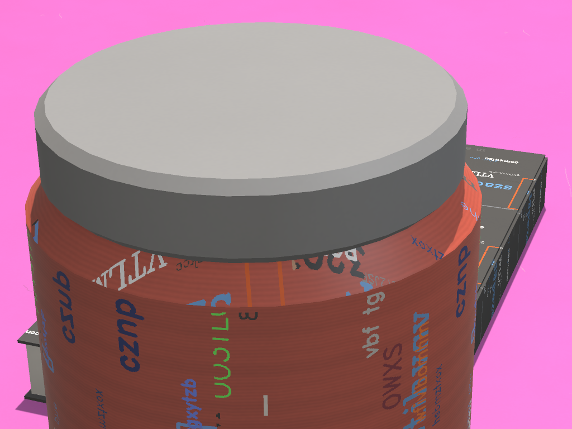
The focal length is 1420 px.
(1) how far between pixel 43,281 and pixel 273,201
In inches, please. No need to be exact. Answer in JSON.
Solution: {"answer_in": 2}
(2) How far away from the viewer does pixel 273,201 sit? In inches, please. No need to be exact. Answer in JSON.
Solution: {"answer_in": 9}
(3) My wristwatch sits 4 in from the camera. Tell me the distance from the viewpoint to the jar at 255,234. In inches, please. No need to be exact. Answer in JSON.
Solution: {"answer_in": 9}
